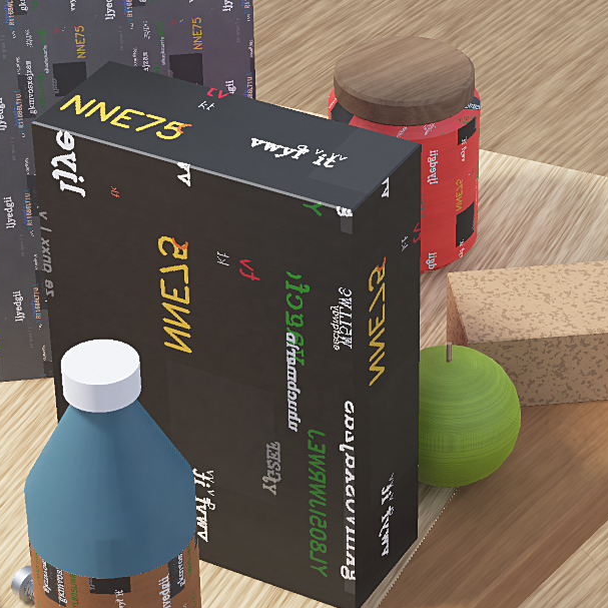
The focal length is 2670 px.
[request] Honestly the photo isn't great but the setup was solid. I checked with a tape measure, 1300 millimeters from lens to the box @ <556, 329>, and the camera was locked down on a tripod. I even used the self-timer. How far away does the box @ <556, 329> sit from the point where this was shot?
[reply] 1300 millimeters
